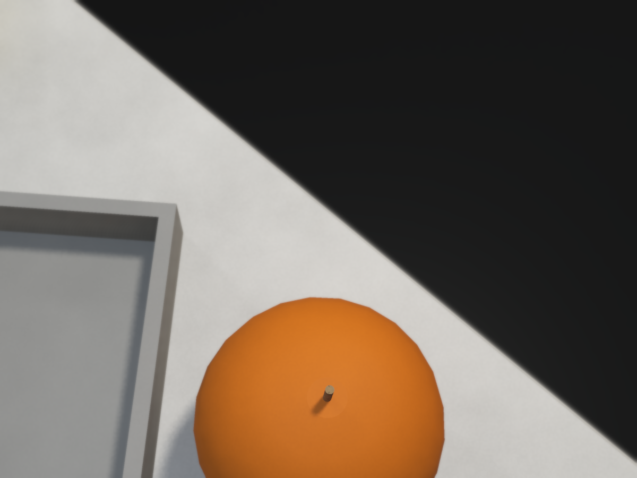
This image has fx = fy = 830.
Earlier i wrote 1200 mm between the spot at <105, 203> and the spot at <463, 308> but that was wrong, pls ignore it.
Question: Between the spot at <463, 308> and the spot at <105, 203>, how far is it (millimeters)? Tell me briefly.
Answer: About 990 mm, straight-line.

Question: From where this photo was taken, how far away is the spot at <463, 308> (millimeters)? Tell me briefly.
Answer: About 1245 mm from the camera.

